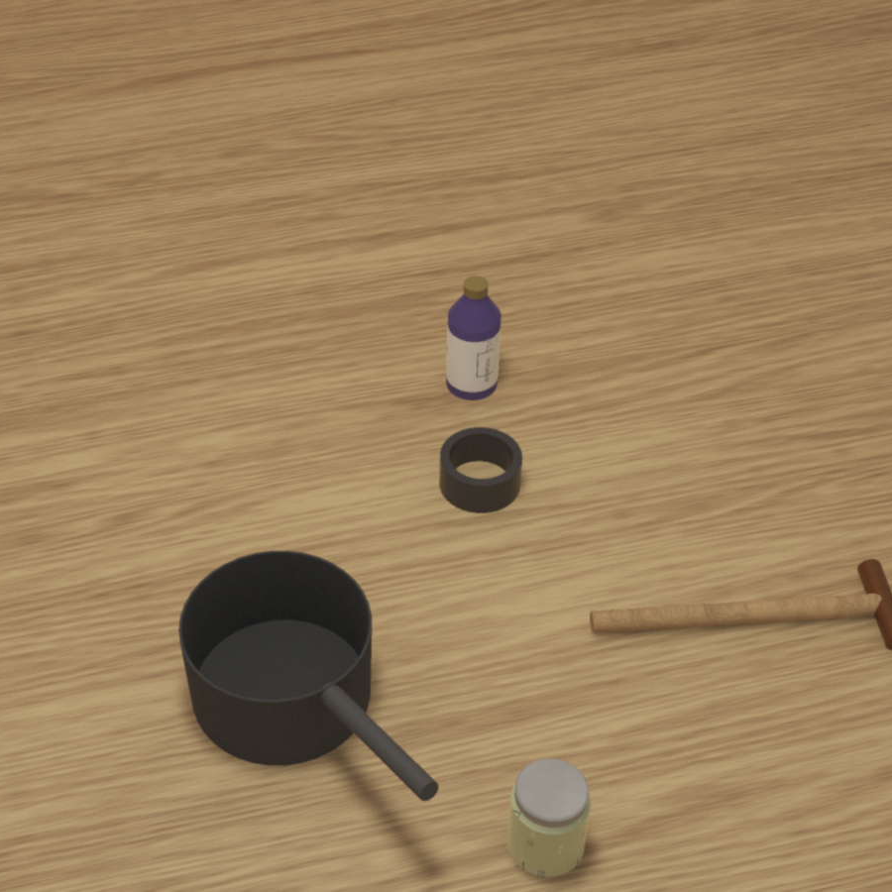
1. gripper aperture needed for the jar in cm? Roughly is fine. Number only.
7
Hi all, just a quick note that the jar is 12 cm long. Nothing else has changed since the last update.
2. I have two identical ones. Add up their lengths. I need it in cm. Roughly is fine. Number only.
24
